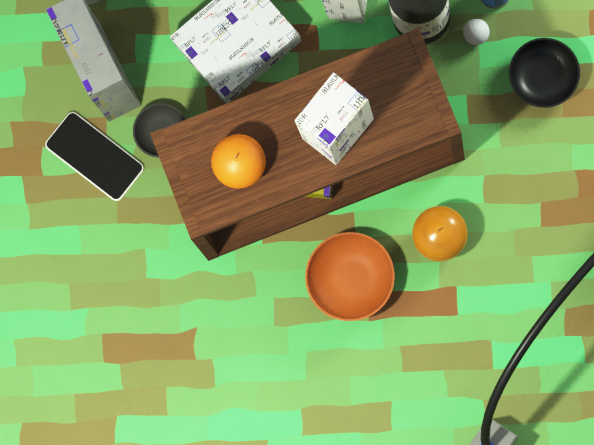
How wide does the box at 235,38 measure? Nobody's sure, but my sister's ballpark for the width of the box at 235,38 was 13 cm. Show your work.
Distance from the camera ~ 469.8 cm
Endpoints: (197, 70), (274, 5)
Size in pixels = sqrt((274 - 197)**2 + (70 - 5)**2) = 101 px
Focal length ~ 3130 px
Physical size = distance from the camera * size in pixels / focal length = 469.8 * 101 / 3130 = 15.2 cm
